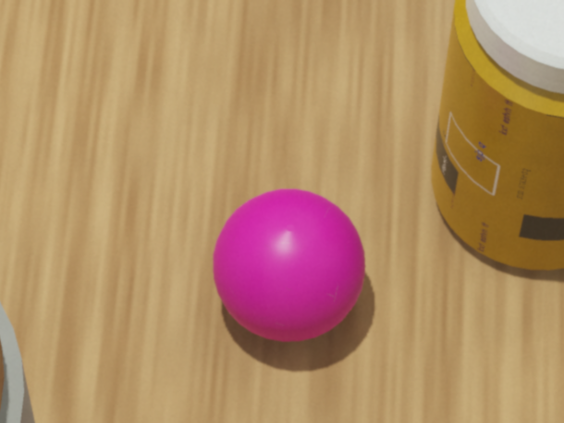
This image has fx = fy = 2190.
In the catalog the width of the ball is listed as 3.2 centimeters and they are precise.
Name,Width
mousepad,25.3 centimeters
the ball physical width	3.2 centimeters
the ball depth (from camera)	45.4 centimeters
